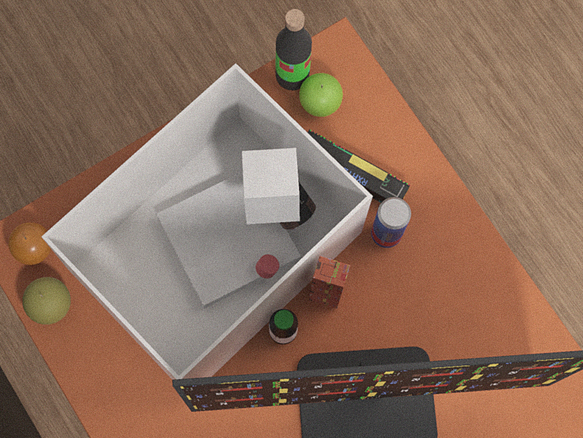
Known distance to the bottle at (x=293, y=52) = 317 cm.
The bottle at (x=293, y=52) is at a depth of 317 cm.
